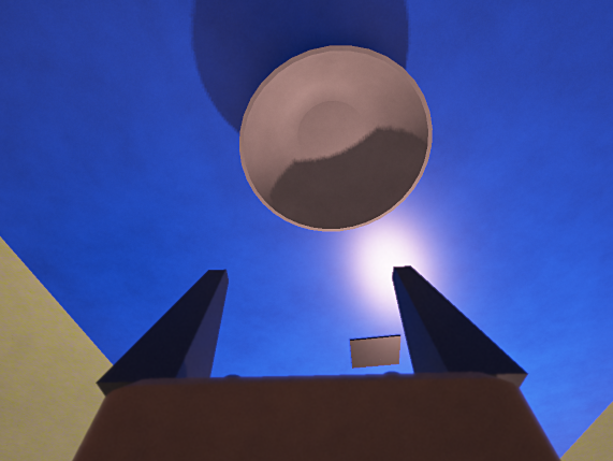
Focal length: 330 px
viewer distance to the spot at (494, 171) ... 314 mm
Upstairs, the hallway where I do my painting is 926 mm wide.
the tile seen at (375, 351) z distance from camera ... 484 mm
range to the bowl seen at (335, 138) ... 289 mm
